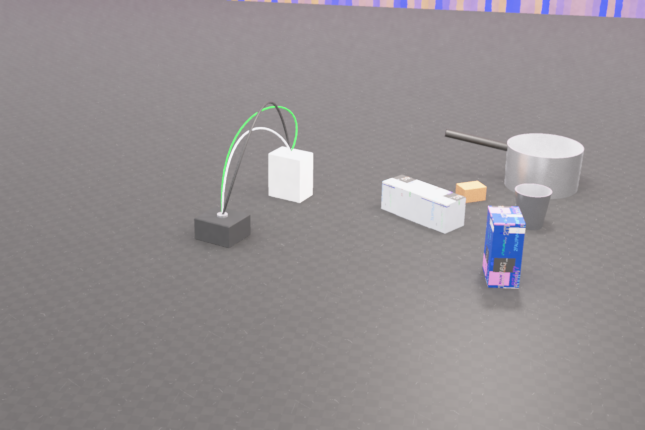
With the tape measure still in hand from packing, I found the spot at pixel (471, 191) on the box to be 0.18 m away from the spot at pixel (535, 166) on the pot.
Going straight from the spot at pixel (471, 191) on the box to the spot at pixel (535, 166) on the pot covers 0.18 m.
